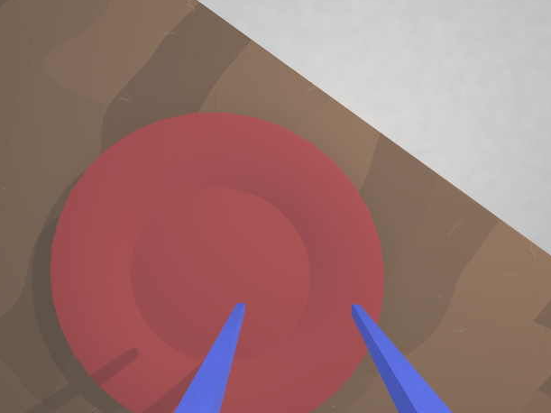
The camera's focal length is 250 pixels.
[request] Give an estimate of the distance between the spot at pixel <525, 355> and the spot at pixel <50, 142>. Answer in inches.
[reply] 16.1 inches
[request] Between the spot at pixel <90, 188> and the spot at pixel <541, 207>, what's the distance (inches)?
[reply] 63.3 inches
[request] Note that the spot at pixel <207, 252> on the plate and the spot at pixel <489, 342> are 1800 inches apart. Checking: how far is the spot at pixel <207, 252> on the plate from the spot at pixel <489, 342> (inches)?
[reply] I think there's been a mix-up: it looks like 9.3 inches, not 1800 inches.
